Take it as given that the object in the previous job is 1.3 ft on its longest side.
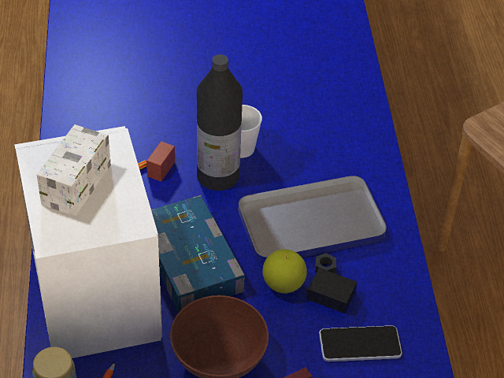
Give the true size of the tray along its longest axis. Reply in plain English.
The overall length of the tray works out to 0.9 ft.
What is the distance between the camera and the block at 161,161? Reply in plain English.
The depth of the block at 161,161 is 7.4 ft.
